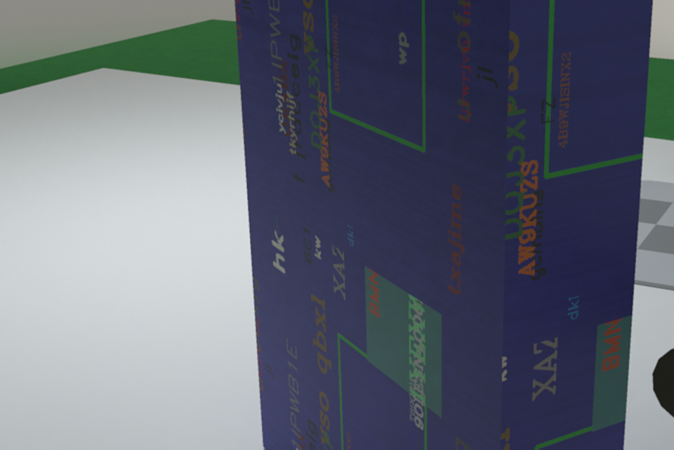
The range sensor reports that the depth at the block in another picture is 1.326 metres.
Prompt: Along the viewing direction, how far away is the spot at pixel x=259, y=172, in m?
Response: Estimated at 0.476 metres.

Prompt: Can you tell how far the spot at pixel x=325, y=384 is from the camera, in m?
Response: Approximately 0.456 metres.

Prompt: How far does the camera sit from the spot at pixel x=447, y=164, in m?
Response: Its depth is about 0.34 metres.

